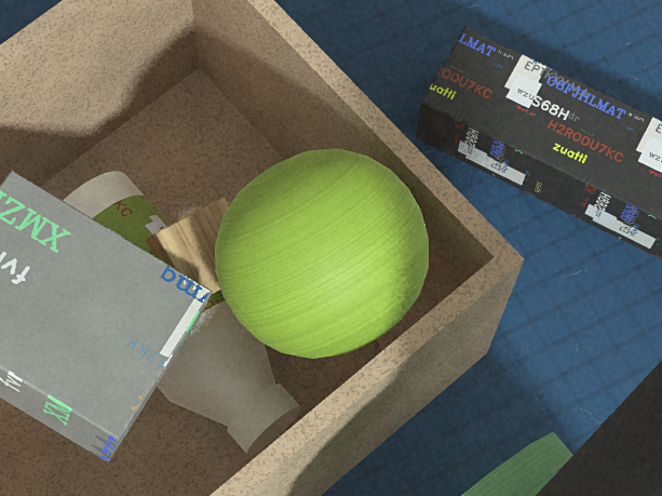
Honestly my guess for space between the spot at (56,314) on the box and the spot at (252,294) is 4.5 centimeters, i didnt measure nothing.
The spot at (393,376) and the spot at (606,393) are 15.1 centimeters apart.
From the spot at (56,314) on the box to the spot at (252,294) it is 7.5 centimeters.
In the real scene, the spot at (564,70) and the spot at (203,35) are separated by 17.6 centimeters, point to point.
